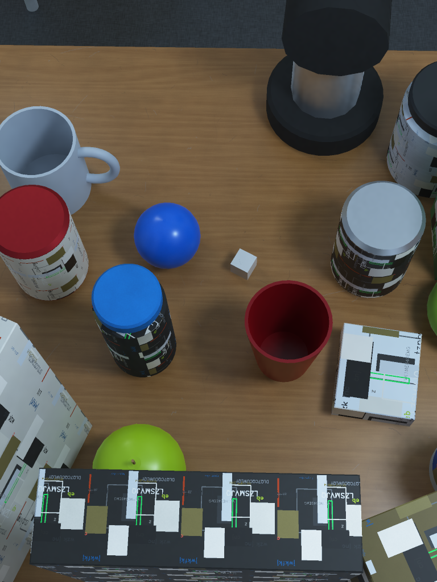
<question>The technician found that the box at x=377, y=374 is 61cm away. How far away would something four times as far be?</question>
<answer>244cm.</answer>
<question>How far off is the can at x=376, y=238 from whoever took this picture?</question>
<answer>57.9cm.</answer>
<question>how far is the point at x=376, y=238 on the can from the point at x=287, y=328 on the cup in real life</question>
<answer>10.3cm.</answer>
